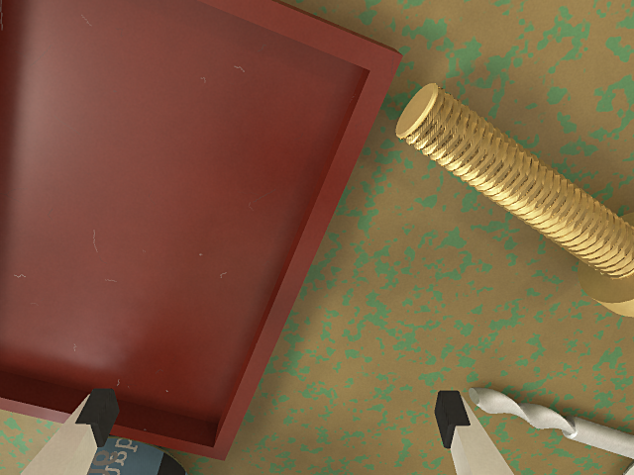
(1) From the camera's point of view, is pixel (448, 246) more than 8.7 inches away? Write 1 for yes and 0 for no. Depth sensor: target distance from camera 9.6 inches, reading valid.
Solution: 1
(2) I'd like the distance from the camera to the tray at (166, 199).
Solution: Approximately 8.9 inches
